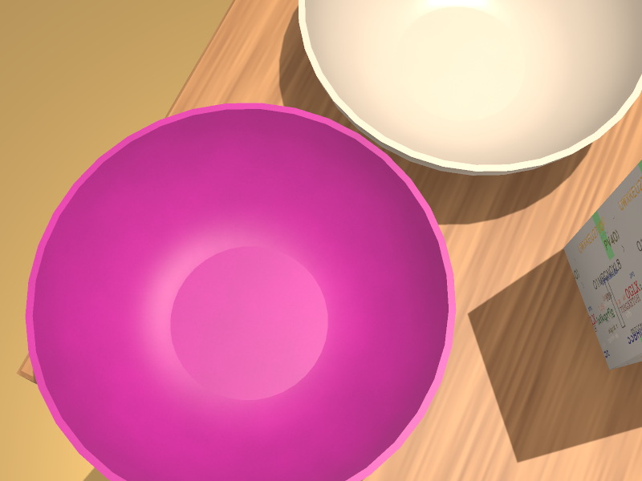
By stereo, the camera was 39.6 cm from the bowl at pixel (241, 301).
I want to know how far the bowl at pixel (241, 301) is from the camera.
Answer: 39.6 cm
